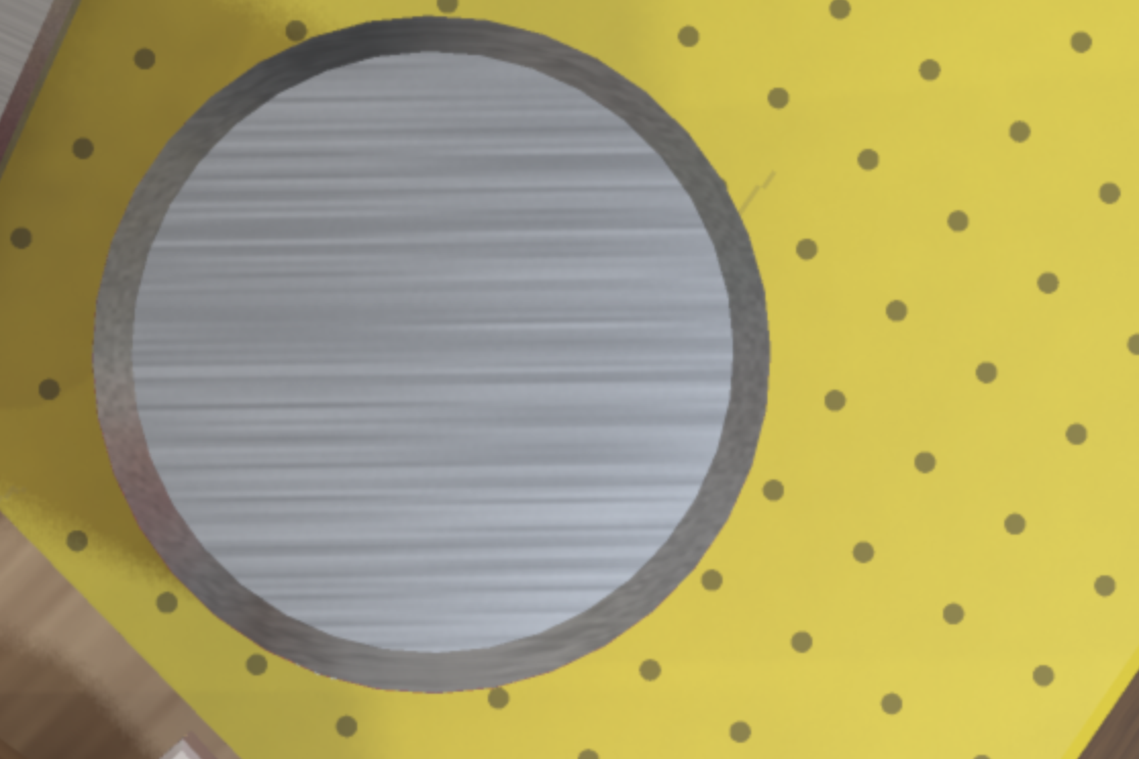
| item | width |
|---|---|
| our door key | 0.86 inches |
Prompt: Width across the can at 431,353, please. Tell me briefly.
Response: Roughly 2.6 inches.

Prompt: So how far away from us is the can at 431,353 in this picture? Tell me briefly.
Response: The camera is 16.6 inches from the can at 431,353.

